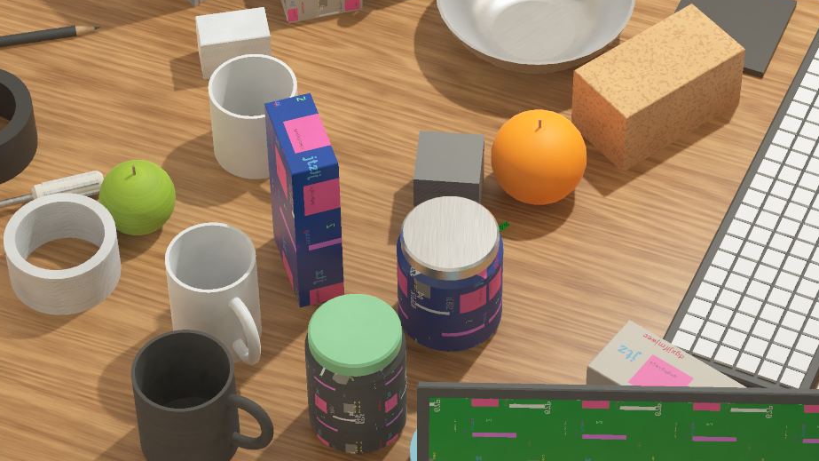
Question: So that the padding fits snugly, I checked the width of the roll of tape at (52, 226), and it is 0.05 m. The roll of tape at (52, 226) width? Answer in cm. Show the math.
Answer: Physical size = 5.0 cm (from the question)
So the width is 5.0 cm.
